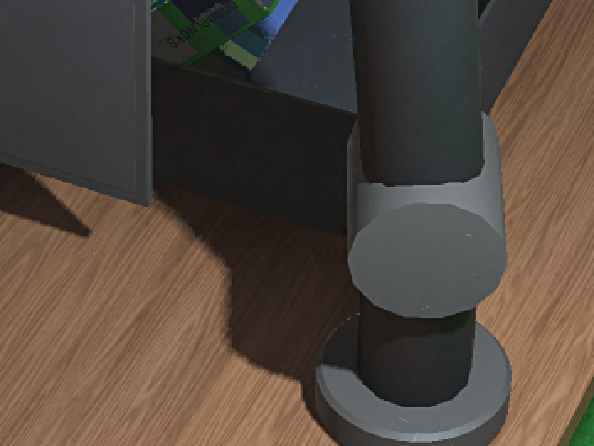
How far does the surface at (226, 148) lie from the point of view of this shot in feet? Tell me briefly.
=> Along the camera's viewing axis, the surface at (226, 148) is 7.7 feet out.
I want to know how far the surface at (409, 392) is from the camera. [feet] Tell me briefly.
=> The z-distance from the camera to the surface at (409, 392) is 7.1 feet.
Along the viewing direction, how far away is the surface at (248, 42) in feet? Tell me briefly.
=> The surface at (248, 42) sits 7.9 feet from the camera.
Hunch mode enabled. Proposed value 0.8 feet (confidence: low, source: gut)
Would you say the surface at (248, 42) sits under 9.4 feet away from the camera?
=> Yes.
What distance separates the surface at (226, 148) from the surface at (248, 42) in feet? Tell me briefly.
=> Taking depth into account, the surface at (226, 148) and the surface at (248, 42) are 0.3 feet apart.
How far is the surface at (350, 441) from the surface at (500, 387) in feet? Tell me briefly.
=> Between the surface at (350, 441) and the surface at (500, 387), the distance is 0.4 feet.
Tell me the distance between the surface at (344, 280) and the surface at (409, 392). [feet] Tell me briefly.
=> A string stretched from the surface at (344, 280) to the surface at (409, 392) would measure 0.6 feet.
